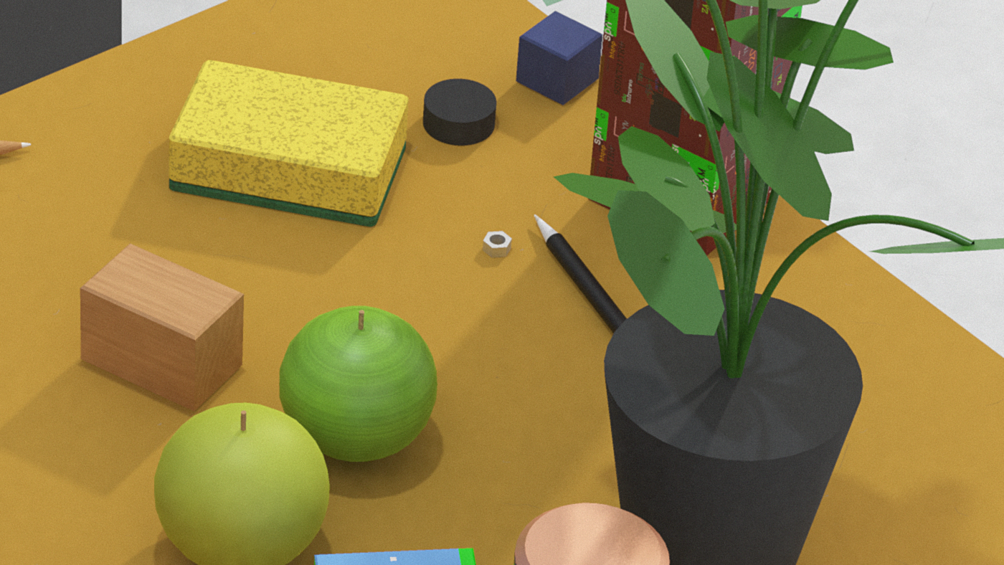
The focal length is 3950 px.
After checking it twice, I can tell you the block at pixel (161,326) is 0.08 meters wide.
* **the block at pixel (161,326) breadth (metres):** 0.08
